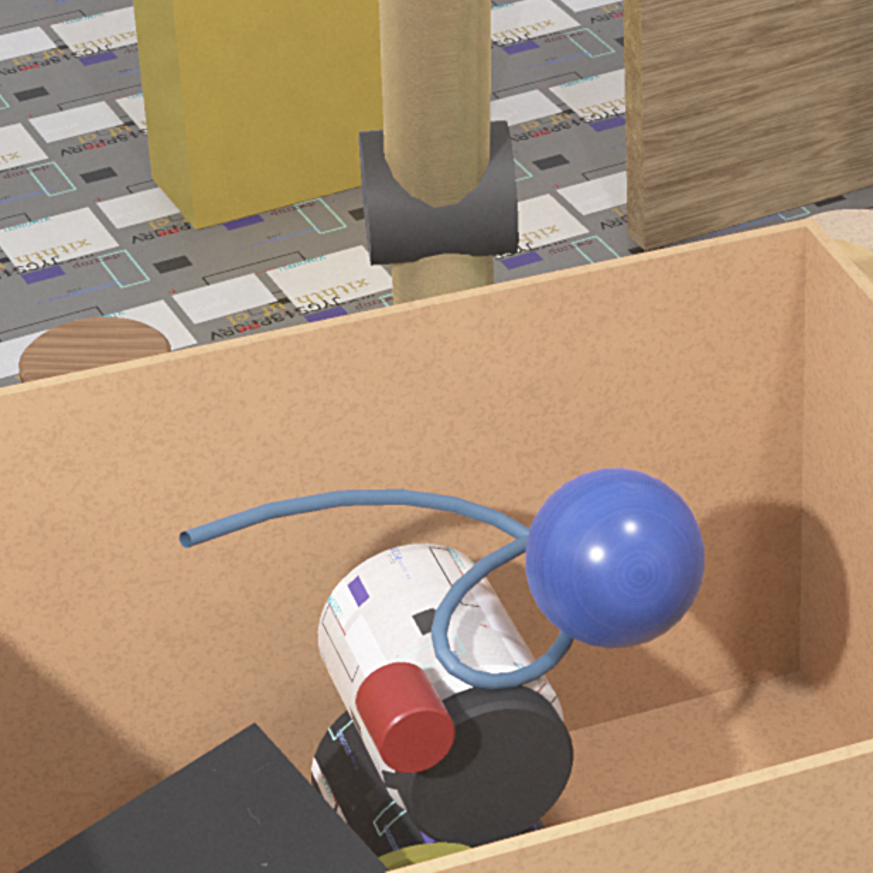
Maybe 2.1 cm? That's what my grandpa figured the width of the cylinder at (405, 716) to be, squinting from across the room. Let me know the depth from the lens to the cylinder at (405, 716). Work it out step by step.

Physical span: about 2.6 cm
Opposite edges: (369, 735), (440, 699)
Span in the image = sqrt((440 - 369)^2 + (735 - 699)^2) = 80 px
Focal length: about 3090 px
Distance from the camera = focal length * physical span / span in the image = 3090 * 2.6 / 80 = 100.4 cm
